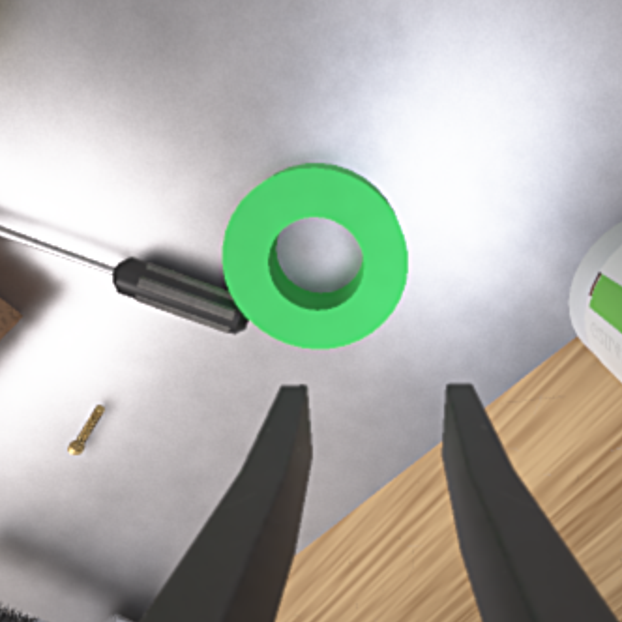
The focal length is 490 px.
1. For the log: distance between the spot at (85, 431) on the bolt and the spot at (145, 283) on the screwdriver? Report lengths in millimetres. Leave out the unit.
80
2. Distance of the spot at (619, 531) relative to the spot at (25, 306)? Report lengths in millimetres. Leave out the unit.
286
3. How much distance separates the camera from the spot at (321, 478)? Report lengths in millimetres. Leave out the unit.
221
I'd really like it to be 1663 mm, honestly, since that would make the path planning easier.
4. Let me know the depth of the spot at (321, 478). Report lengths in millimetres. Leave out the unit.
221
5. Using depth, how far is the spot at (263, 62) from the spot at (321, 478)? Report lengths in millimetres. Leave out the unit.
167
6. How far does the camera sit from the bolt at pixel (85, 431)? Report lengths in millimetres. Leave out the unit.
216
